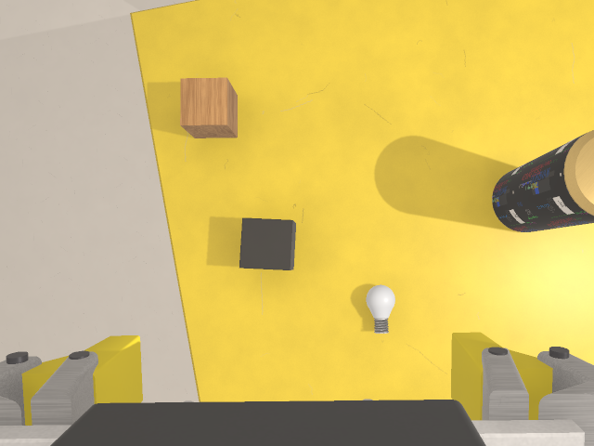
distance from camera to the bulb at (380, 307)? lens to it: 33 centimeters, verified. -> 33 centimeters
